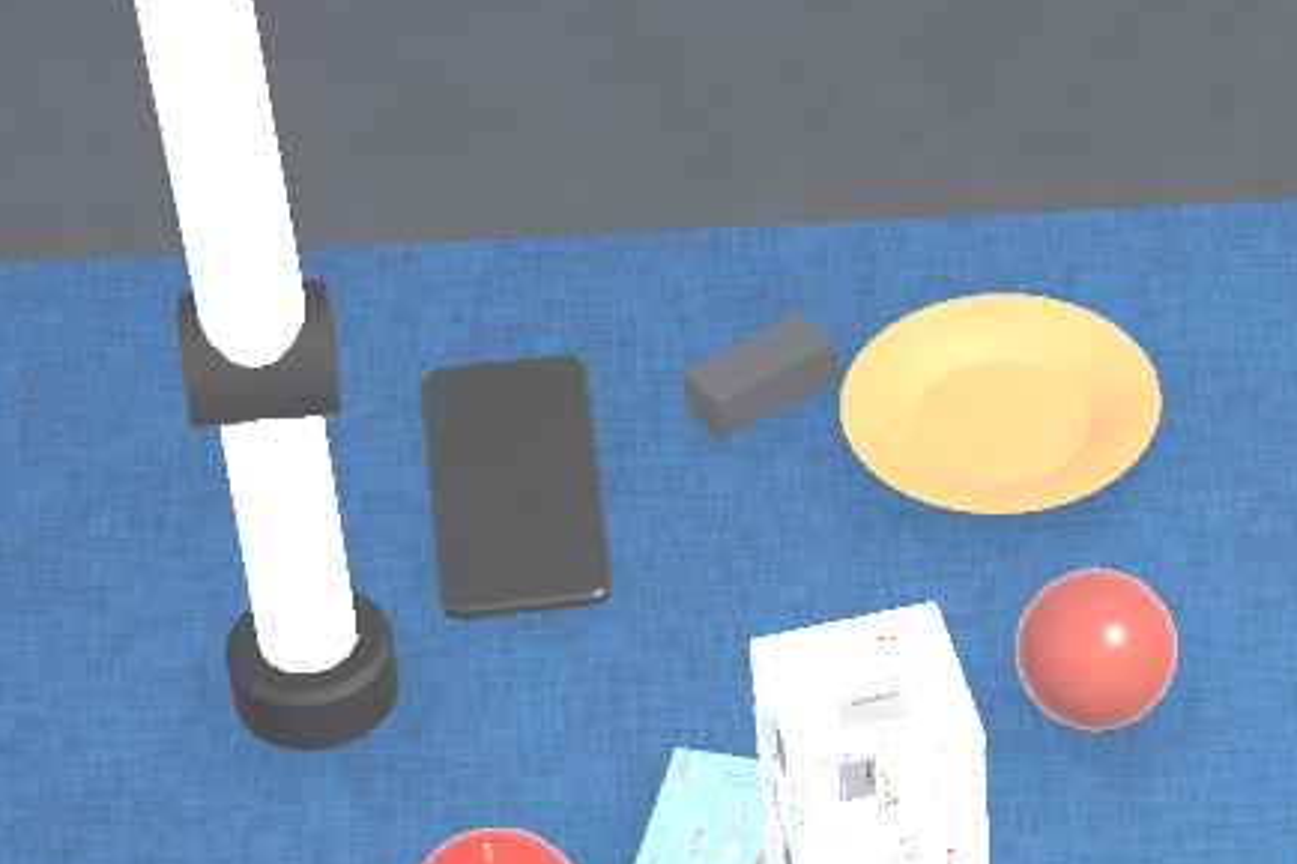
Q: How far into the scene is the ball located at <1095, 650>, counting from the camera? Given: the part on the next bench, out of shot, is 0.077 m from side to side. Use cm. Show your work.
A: Actual size ~ 6.5 cm
Edge pixels: (1017, 648), (1175, 648)
Size in the image = 1175 - 1017 = 158 px
Focal length ~ 5050 px
Depth = focal length * actual size / size in the image = 5050 * 6.5 / 158 = 207.8 cm
